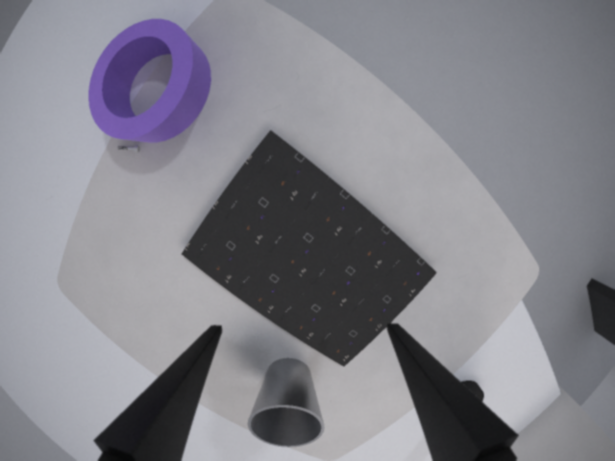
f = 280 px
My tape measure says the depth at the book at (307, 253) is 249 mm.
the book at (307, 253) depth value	249 mm
